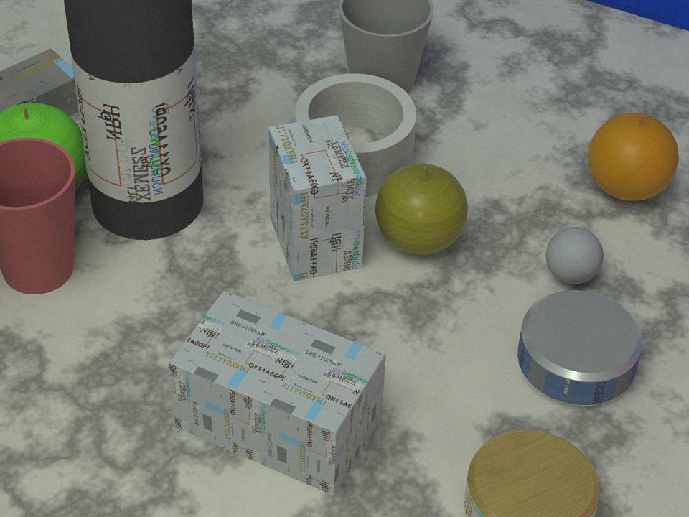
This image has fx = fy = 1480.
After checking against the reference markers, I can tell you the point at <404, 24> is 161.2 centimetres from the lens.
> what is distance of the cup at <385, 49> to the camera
~153.9 centimetres.
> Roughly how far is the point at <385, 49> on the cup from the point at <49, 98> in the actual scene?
~35.3 centimetres.
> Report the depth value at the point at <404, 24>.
161.2 centimetres.
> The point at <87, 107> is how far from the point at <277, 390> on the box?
~33.4 centimetres.
